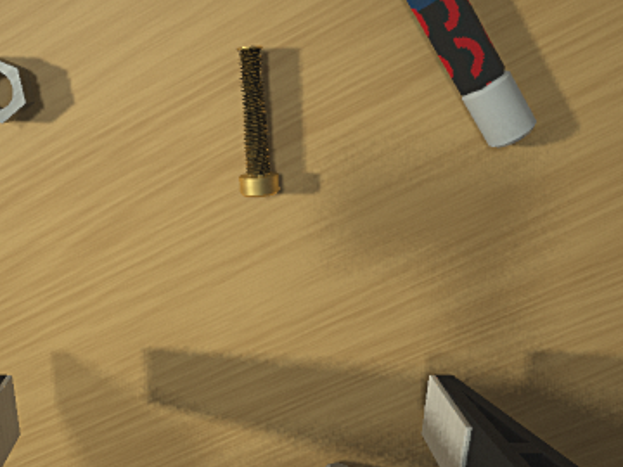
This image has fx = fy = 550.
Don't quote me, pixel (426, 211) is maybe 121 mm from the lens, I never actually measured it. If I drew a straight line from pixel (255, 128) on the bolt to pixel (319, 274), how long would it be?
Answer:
About 42 mm.
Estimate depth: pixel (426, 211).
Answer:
About 143 mm.
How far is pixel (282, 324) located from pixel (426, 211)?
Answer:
About 46 mm.
